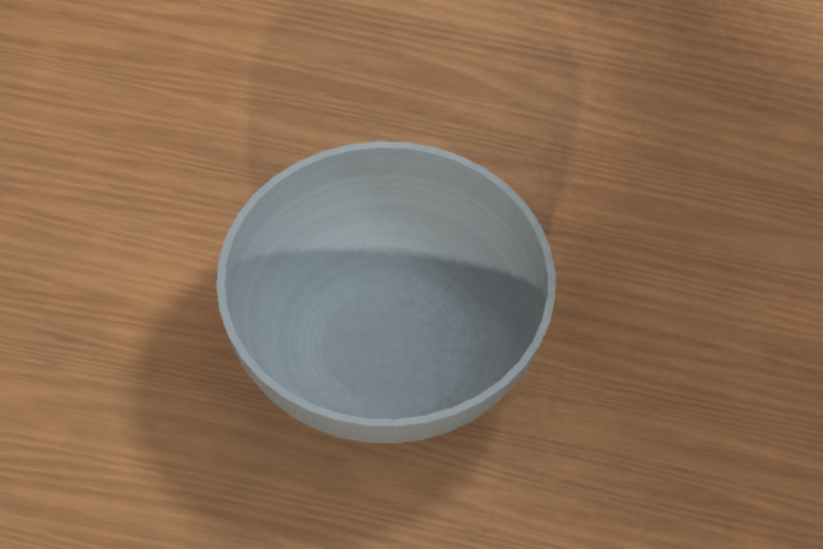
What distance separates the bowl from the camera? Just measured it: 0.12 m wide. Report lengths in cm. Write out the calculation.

Actual size = 12.0 cm (your figure)
Edges: (218, 292), (554, 292)
Size in the image = 554 − 218 = 336 px
Focal length ≈ 3020 px
Depth = focal length × actual size ÷ size in the image = 3020 × 12.0 ÷ 336 = 107.9 cm
